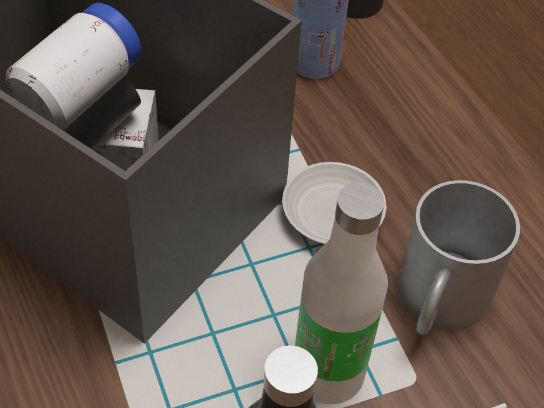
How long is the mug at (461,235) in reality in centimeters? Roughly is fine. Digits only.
13
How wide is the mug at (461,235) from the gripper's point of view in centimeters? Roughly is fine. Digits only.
8
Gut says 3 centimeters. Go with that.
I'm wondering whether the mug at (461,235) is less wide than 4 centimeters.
No
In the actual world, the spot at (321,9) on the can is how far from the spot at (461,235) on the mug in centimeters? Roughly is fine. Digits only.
25
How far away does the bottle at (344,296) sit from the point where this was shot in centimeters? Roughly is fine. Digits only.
68
